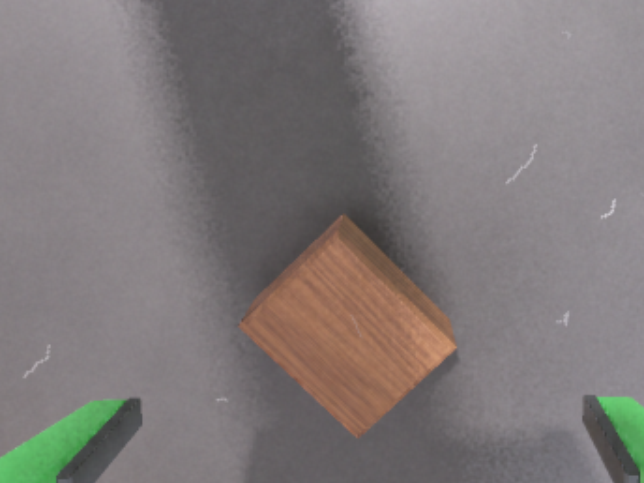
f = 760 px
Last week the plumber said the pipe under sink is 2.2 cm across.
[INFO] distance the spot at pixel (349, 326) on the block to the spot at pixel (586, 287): 8.1 cm
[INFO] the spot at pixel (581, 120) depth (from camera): 22.5 cm
